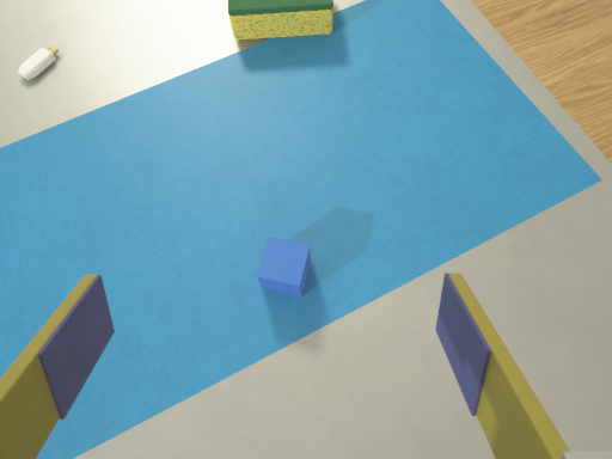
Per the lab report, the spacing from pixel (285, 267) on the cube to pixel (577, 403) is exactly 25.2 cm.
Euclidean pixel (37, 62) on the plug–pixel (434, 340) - 50 cm.
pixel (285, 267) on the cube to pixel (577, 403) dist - 25.2 cm.
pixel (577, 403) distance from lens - 34.3 cm.
